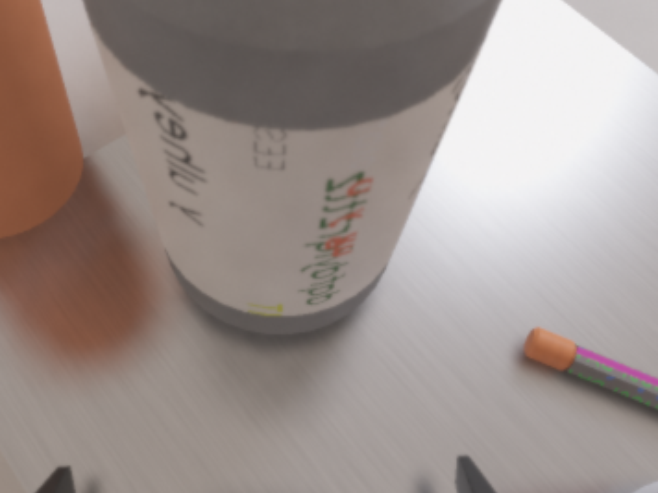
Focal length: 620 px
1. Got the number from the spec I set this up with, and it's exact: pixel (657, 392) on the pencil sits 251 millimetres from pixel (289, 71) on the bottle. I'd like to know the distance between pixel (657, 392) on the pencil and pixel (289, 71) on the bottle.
251 millimetres
